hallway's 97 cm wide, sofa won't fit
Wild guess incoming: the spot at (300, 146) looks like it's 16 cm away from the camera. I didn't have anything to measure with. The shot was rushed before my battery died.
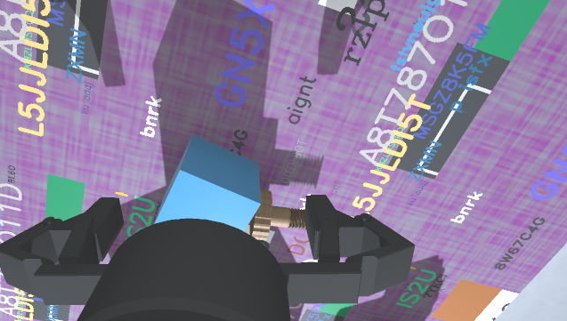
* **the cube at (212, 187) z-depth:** 16 cm
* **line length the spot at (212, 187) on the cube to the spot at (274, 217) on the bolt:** 5 cm
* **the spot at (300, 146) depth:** 20 cm
